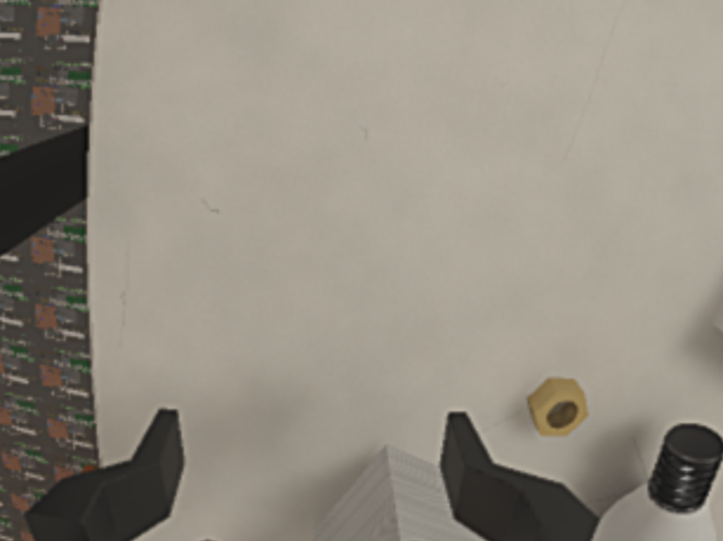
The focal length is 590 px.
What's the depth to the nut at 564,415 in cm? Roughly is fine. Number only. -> 21
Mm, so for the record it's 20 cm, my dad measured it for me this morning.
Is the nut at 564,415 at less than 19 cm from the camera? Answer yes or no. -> no
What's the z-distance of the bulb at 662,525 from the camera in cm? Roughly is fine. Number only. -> 18
